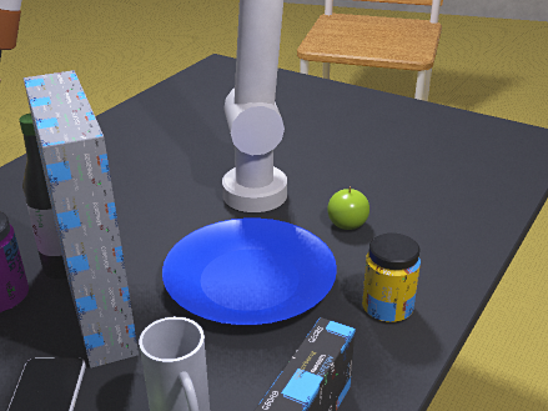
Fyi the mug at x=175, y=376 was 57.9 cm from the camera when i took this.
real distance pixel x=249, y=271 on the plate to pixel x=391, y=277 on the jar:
18.4 cm
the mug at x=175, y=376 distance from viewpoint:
57.9 cm
